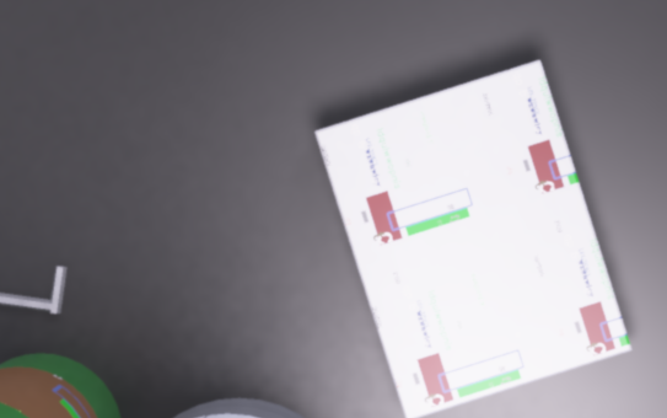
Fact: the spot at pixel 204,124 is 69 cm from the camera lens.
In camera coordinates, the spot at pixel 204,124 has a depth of 69 cm.
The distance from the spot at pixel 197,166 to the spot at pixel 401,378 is 9.2 cm.
